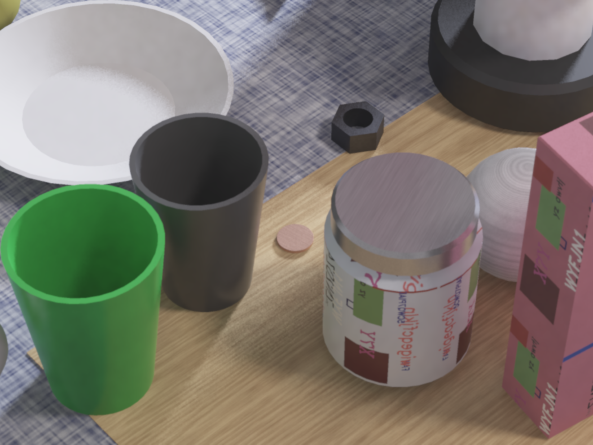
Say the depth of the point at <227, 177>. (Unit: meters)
Its depth is about 0.807 m.
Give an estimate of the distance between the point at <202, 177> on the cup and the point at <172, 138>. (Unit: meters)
0.031 m
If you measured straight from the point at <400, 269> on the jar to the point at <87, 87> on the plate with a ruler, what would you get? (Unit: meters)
Close to 0.28 m.
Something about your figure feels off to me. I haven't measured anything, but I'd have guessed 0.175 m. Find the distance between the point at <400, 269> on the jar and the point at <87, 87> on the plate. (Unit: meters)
Somewhere around 0.28 m.
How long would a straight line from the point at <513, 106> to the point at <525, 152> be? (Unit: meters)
0.092 m
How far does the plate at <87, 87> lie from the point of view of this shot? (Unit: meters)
About 0.922 m from the camera.
